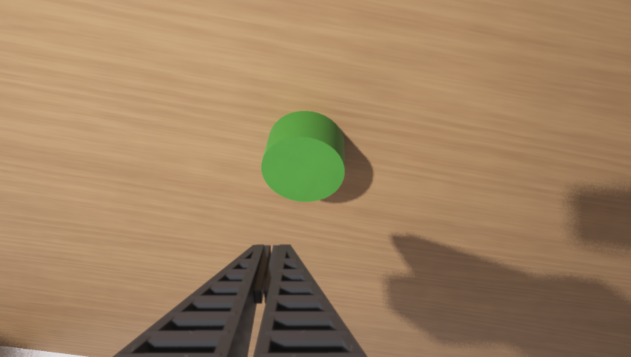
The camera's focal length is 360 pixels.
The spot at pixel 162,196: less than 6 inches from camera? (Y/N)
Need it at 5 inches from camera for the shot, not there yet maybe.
N.
